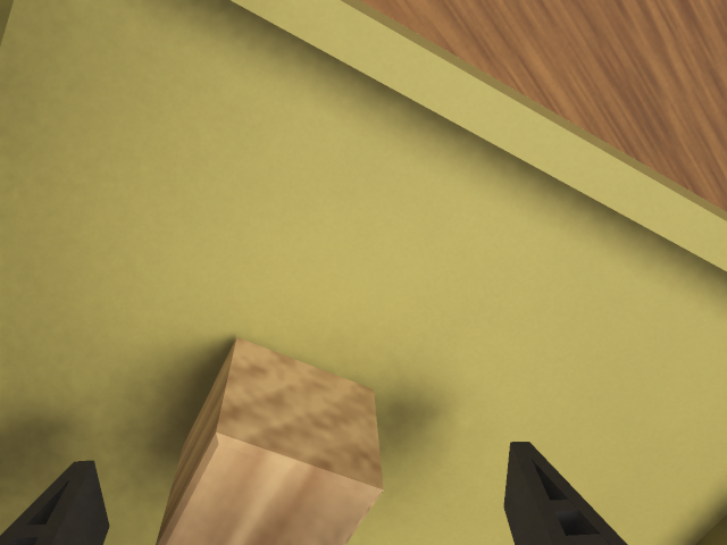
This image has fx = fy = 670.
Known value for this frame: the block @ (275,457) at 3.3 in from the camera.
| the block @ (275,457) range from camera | 3.3 in |
